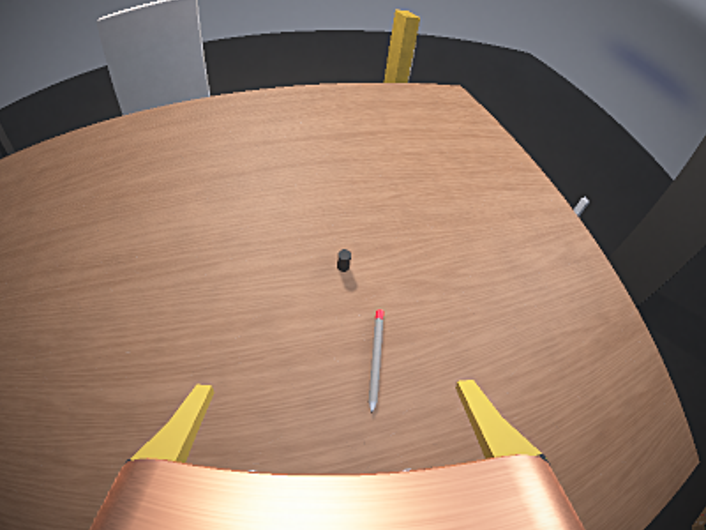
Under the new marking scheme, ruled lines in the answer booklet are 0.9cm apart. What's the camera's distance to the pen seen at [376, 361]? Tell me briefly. Approximately 40.3cm.
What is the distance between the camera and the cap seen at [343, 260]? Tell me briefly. I'd estimate 46.5cm.
